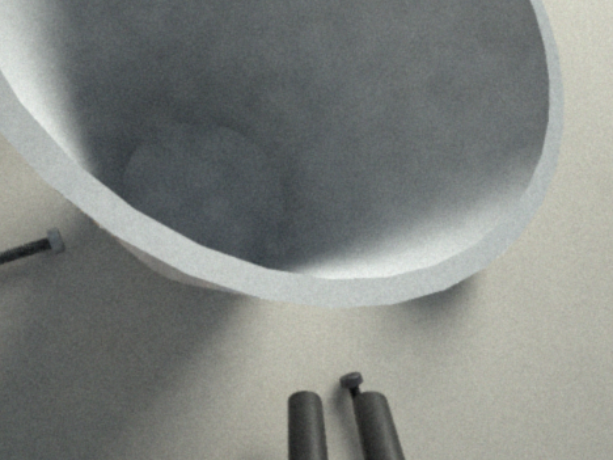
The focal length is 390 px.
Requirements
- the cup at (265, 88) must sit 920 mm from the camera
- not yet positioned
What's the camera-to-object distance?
That's 120 mm.
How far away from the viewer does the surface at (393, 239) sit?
Approximately 71 mm.
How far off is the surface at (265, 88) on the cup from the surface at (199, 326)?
That's roughly 78 mm.
